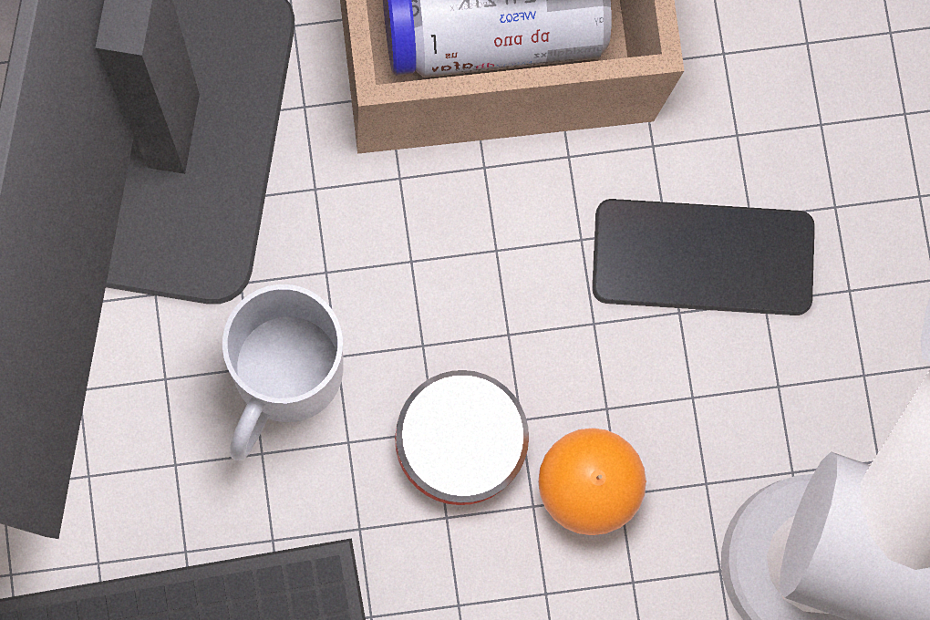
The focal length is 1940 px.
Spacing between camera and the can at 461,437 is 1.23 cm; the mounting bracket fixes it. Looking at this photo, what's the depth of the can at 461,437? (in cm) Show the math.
1.23 cm can't be right, so I'll go by the picture.
Real span ≈ 8.4 cm
Edge pixels: (402, 408), (520, 467)
Span in the image = √((520 - 402)² + (467 - 408)²) = 132 px
Depth = focal length × real span / span in the image = 1940 × 8.4 / 132 = 123.5 cm
